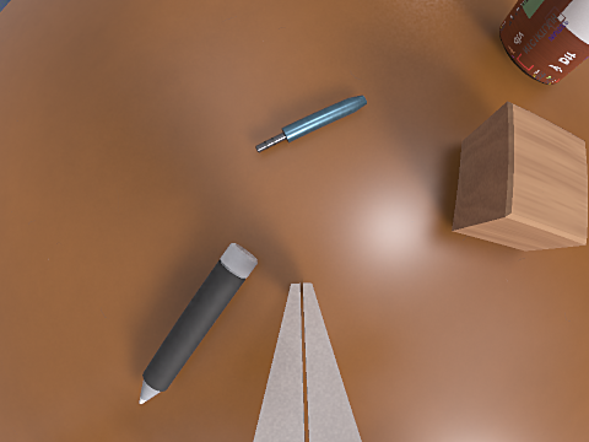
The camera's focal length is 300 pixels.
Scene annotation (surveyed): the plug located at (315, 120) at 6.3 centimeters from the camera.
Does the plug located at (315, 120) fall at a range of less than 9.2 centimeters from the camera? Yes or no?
yes
